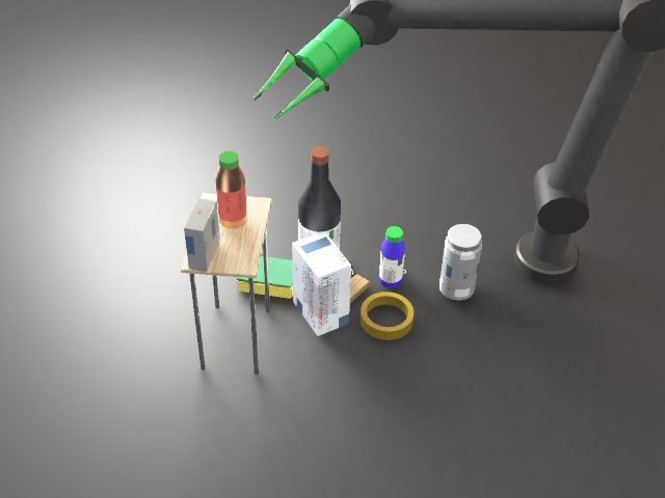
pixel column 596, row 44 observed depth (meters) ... 2.48
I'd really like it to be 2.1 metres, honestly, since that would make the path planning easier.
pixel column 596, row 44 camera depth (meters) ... 2.48
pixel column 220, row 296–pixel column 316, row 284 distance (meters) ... 0.24
